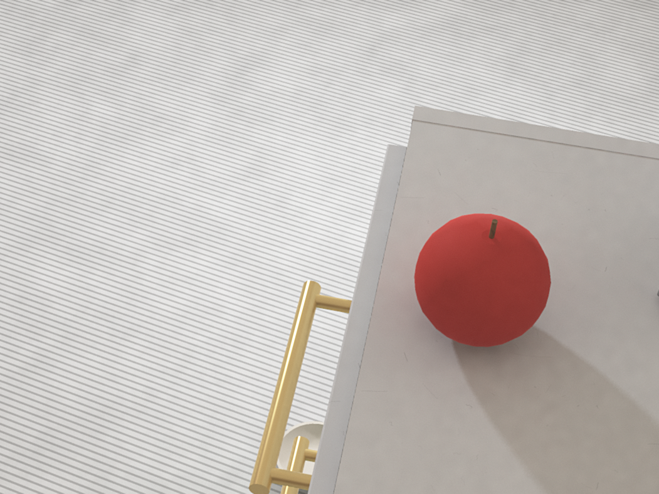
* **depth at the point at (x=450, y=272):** 541 millimeters.
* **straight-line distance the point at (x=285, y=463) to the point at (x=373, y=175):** 466 millimeters.
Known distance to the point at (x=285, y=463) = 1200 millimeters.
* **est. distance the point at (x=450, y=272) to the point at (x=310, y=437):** 739 millimeters.
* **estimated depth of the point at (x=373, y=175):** 1504 millimeters.
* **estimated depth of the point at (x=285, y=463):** 1200 millimeters.
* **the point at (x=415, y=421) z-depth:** 513 millimeters.
